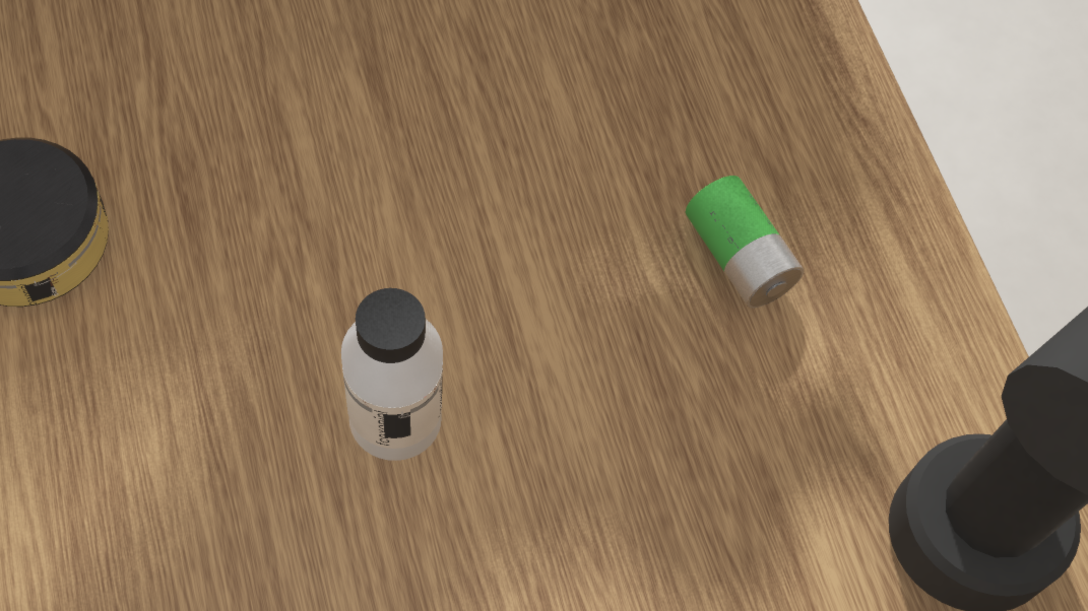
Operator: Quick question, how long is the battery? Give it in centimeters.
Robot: 6.7 centimetres
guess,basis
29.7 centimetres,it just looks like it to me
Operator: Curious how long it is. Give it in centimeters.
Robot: 6.7 centimetres
